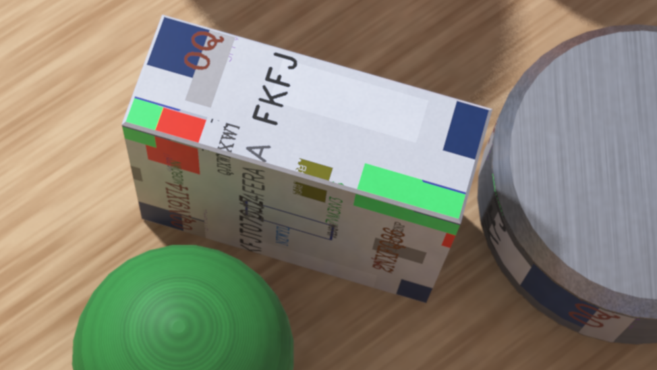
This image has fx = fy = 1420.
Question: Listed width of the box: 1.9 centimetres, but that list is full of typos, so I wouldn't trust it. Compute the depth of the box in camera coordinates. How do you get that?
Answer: Actual span: about 8.4 cm
Edges: (127, 110), (464, 207)
Span in the image = sqrt((464 - 127)^2 + (207 - 110)^2) = 351 px
Depth = focal length * actual span / span in the image = 1420 * 8.4 / 351 = 34.0 cm
